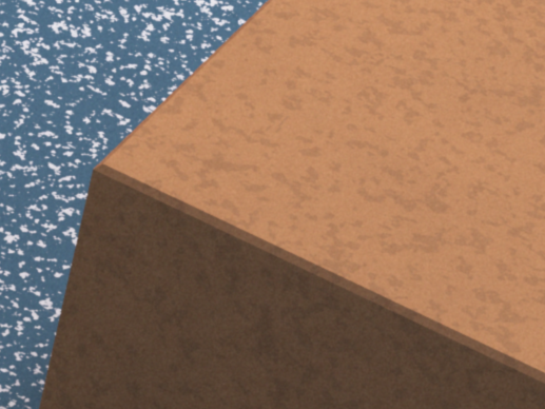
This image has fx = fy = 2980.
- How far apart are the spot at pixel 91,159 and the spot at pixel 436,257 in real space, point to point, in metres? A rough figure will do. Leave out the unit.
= 0.12
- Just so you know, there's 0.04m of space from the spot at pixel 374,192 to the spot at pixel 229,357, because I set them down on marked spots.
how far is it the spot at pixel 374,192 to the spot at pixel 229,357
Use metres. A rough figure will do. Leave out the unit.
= 0.04
